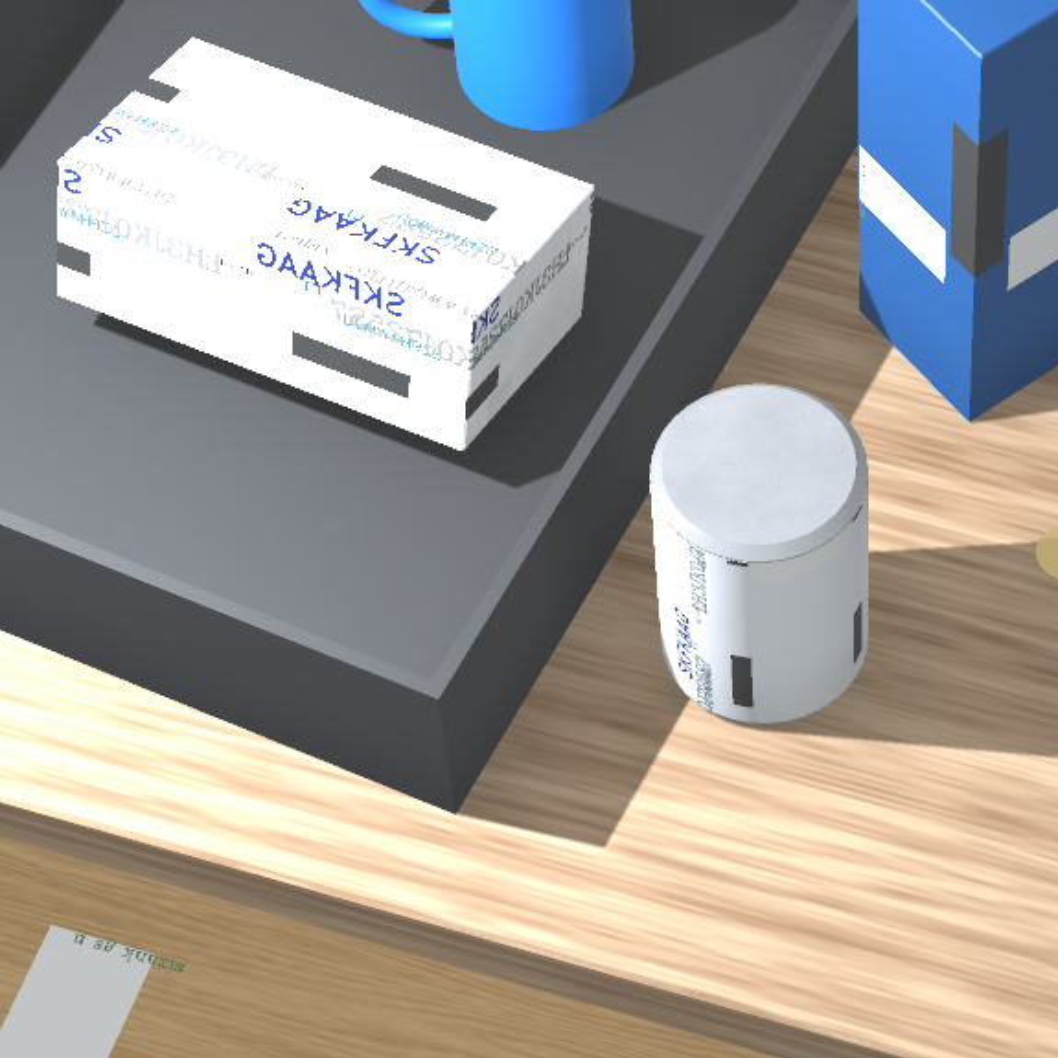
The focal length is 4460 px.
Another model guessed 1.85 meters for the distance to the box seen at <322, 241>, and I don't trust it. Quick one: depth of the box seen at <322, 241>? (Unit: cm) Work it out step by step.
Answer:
Actual size ≈ 11.1 cm
Endpoints: (269, 373), (368, 104)
Size in the image = √((368 − 269)² + (373 − 104)²) = 287 px
Depth = focal length × actual size ÷ size in the image = 4460 × 11.1 ÷ 287 = 172.5 cm
